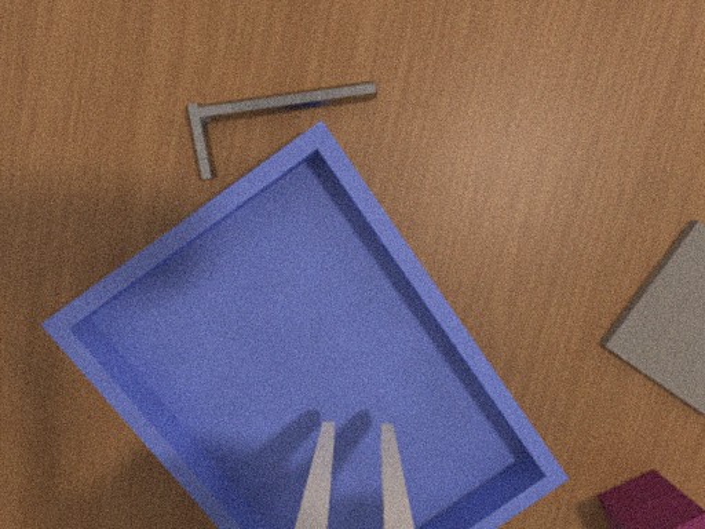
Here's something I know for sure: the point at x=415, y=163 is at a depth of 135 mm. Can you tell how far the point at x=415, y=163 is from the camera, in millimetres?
135 mm
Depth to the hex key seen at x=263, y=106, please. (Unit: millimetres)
126 mm
